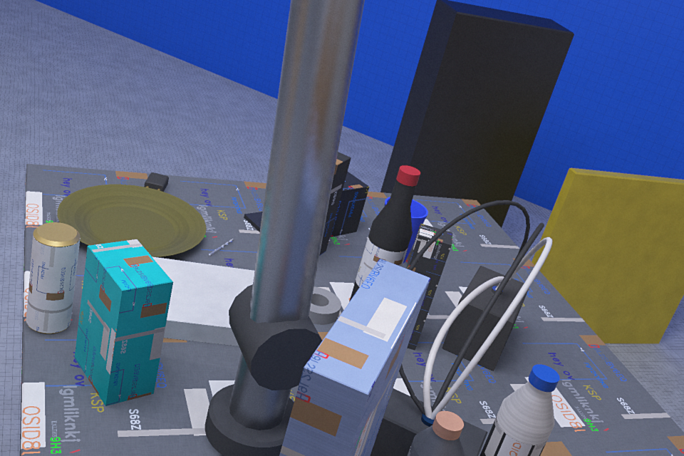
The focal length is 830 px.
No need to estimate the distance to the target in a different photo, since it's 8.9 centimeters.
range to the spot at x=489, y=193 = 257.7 centimeters
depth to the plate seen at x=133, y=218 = 131.9 centimeters
